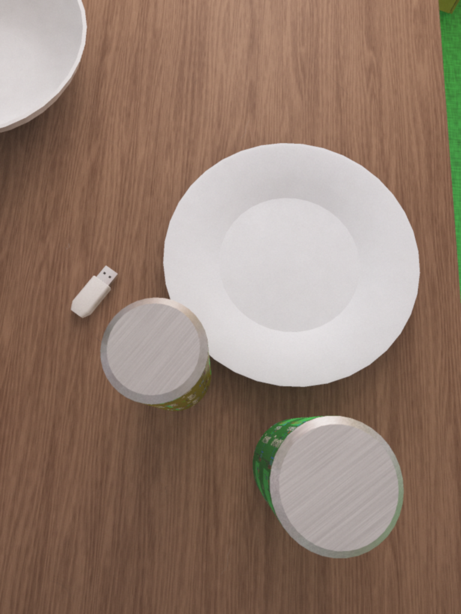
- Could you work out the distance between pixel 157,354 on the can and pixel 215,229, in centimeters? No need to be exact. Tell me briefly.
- About 18 centimetres apart.
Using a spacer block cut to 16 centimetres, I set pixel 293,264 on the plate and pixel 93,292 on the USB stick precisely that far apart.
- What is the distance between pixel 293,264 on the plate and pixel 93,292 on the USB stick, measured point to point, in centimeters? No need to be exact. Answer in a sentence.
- It's 16 centimetres.
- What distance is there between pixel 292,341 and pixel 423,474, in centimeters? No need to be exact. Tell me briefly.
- 14 centimetres
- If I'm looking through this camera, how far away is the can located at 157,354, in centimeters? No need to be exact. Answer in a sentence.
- The camera is 23 centimetres from the can located at 157,354.
